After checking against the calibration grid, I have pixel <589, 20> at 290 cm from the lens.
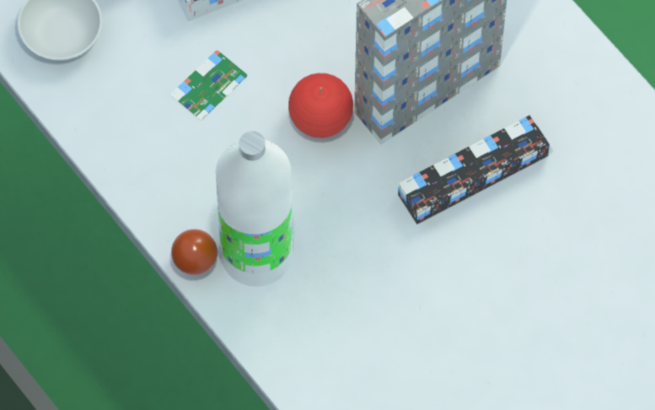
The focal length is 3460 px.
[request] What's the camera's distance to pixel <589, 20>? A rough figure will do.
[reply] 290 cm
